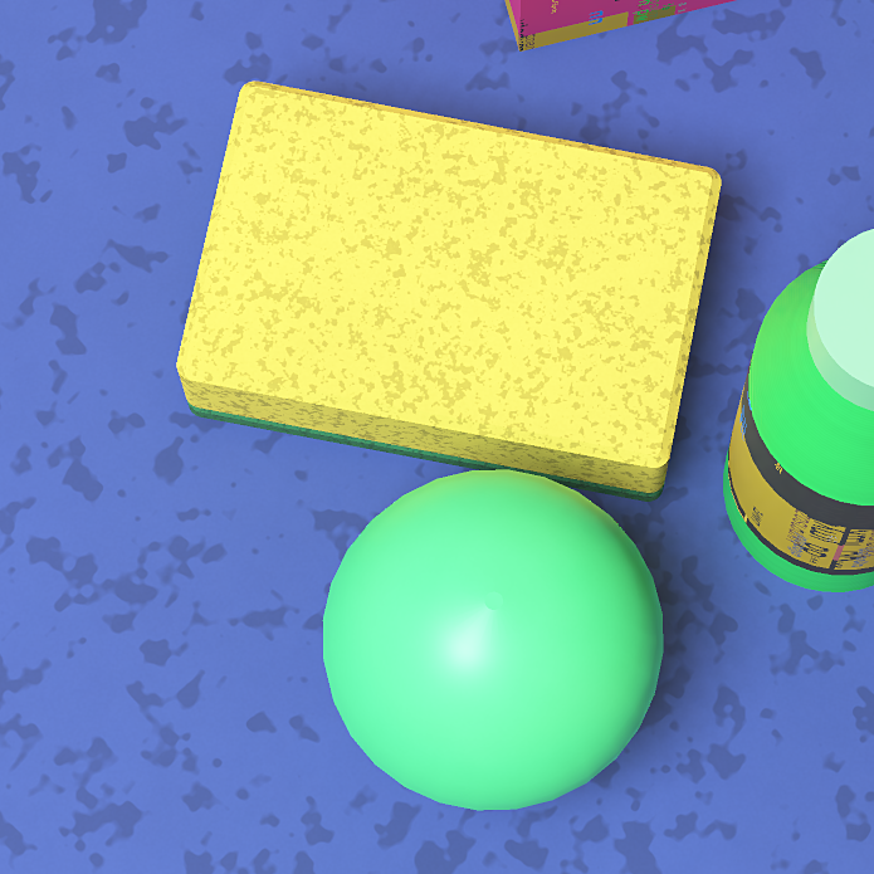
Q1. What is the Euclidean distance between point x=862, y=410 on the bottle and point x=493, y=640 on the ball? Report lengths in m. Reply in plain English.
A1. Straight-line distance, point x=862, y=410 on the bottle to point x=493, y=640 on the ball: 0.08 metres.

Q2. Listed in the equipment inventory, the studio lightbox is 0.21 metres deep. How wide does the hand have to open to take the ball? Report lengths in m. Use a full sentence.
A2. The ball measures 0.06 metres across.

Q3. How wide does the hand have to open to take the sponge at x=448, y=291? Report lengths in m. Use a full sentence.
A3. The sponge at x=448, y=291 has a width of 0.07 metres.

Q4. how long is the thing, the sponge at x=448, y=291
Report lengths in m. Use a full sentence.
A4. The overall length of the sponge at x=448, y=291 works out to 0.1 metres.

